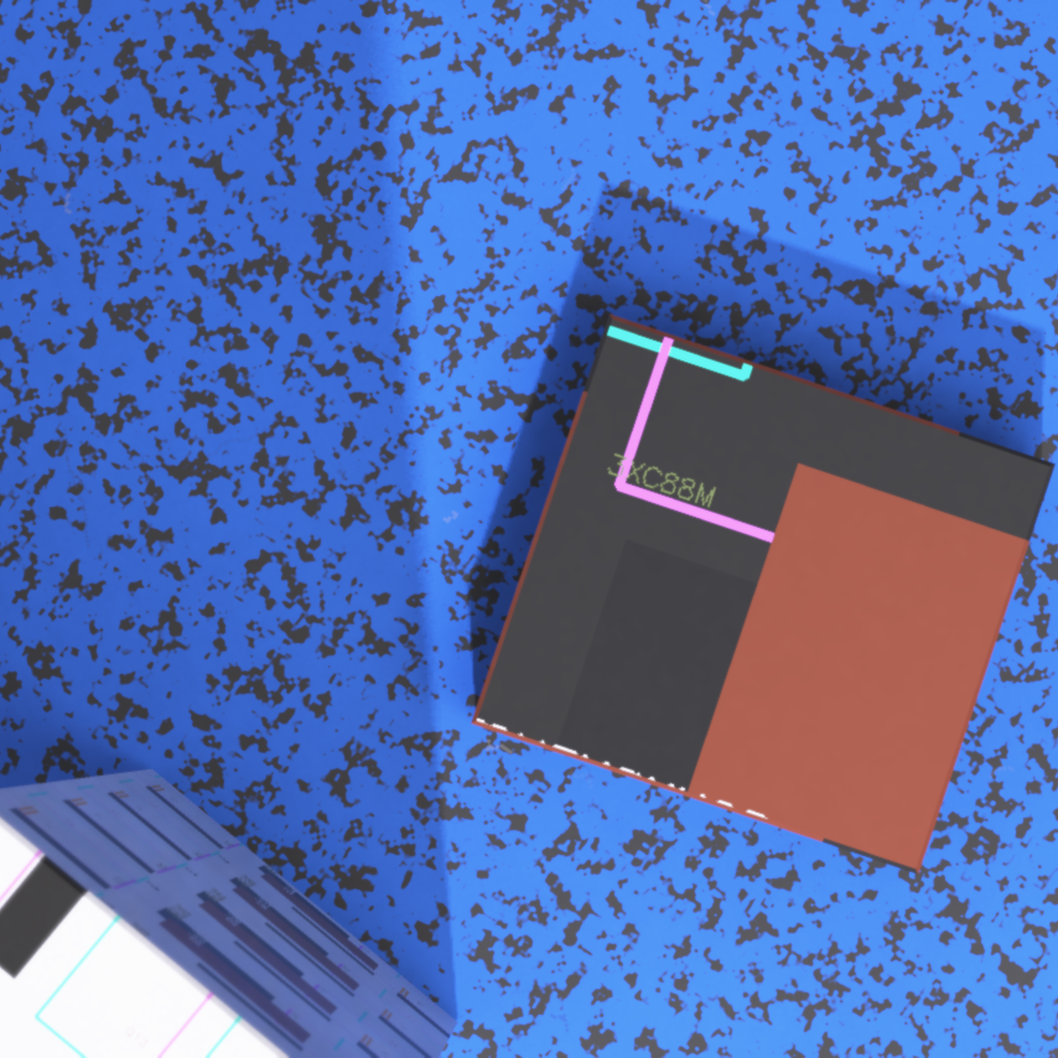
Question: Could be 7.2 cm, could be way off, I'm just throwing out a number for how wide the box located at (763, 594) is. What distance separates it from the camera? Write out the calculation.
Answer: Actual size ~ 8.0 cm
Edges: (541, 519), (987, 669)
Size in pixels = sqrt((987 - 541)**2 + (669 - 519)**2) = 471 px
Focal length ~ 4450 px
Distance = focal length * actual size / size in pixels = 4450 * 8.0 / 471 = 75.6 cm
